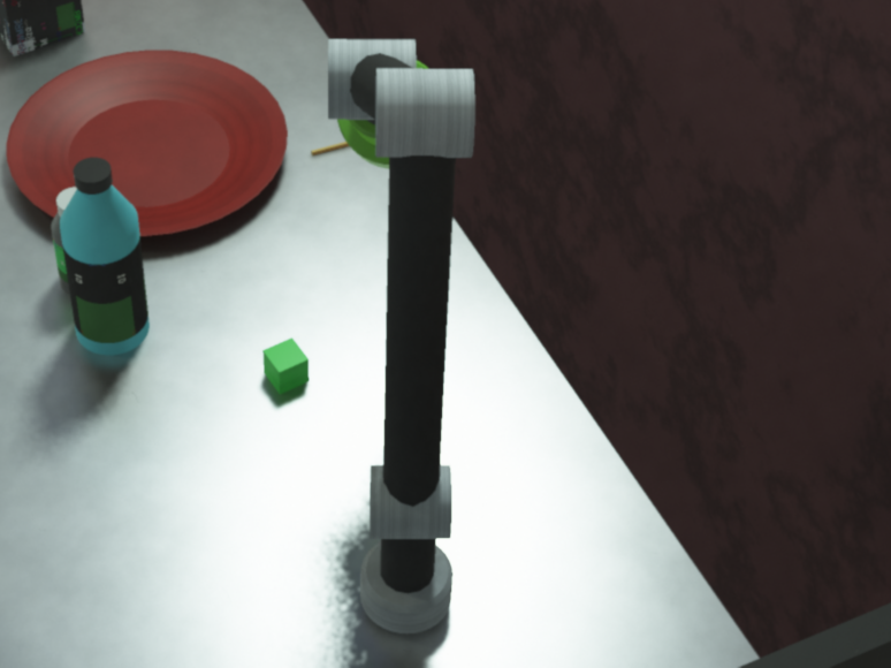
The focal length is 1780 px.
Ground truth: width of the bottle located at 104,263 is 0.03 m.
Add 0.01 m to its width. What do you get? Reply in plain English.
That comes to 0.04 m.

